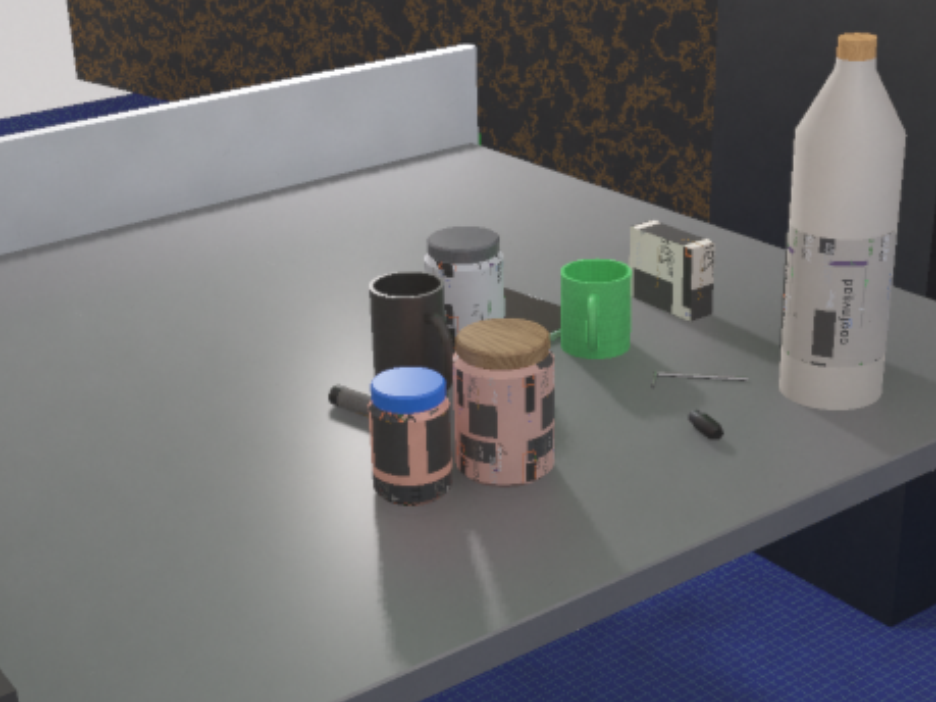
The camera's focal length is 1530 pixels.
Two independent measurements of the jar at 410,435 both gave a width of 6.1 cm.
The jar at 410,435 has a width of 6.1 cm.
